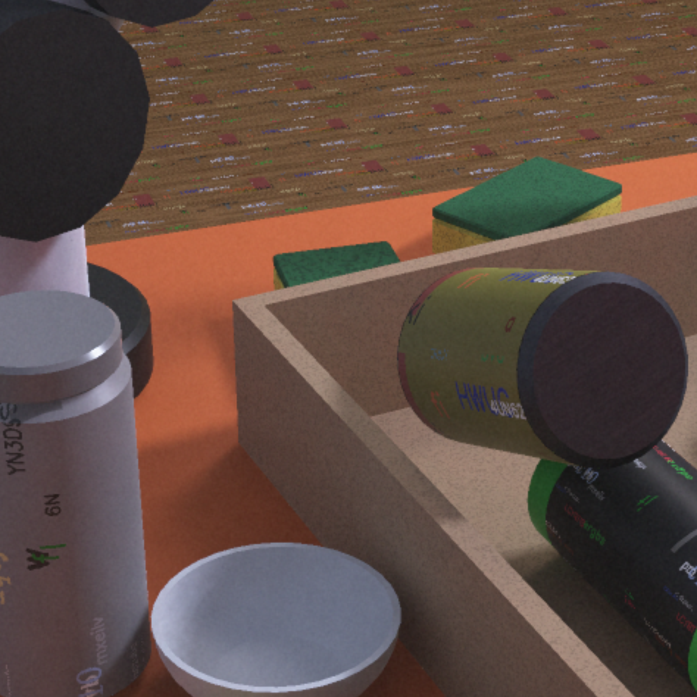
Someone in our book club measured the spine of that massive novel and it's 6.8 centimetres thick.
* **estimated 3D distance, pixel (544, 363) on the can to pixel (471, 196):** 37.7 centimetres
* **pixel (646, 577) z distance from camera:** 77.4 centimetres
